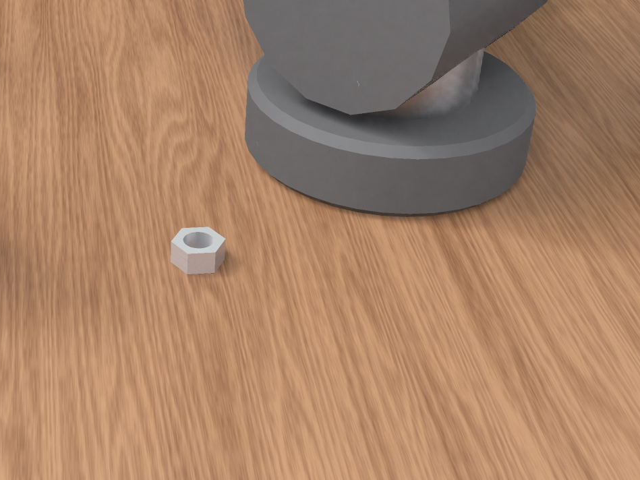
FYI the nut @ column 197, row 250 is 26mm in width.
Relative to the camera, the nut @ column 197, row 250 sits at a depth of 612mm.
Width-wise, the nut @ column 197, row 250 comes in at 26mm.
